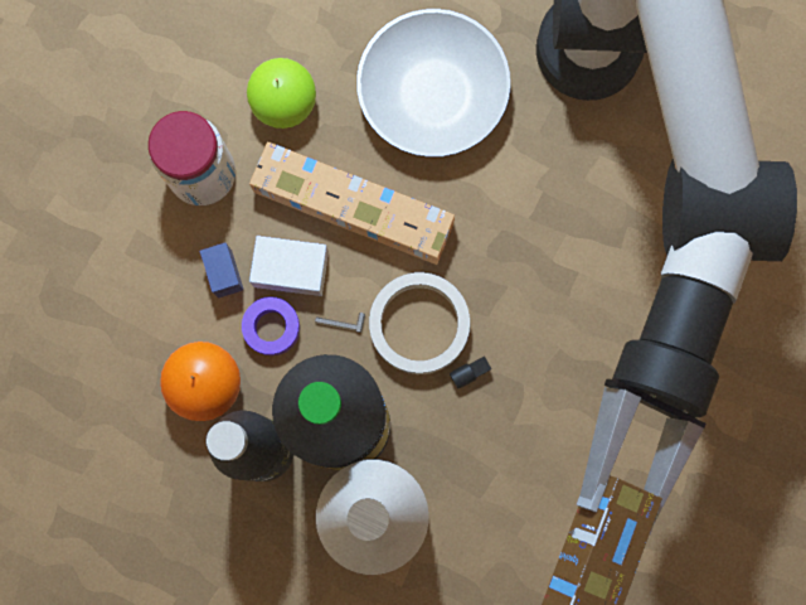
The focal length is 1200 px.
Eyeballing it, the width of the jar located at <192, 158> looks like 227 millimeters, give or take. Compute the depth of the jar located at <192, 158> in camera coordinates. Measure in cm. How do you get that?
Real size ~ 6.6 cm
Opposite edges: (162, 177), (221, 138)
Apparent size = sqrt((221 - 162)**2 + (177 - 138)**2) = 71 px
Depth = focal length * real size / apparent size = 1200 * 6.6 / 71 = 111.5 cm
